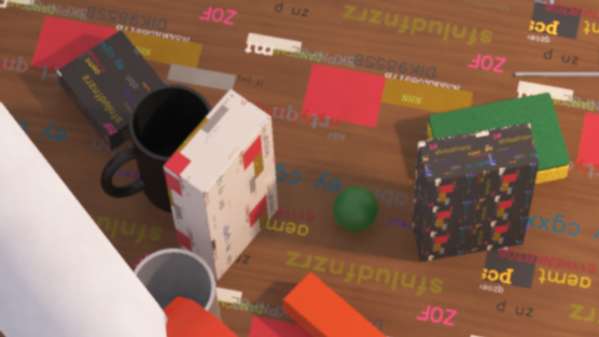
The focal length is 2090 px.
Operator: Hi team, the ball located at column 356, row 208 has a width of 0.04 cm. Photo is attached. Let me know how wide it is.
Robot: It looks closer to 0.04 m, so I'd double-check that 0.04 cm.
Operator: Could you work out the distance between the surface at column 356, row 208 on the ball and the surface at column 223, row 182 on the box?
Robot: Around 0.17 m.
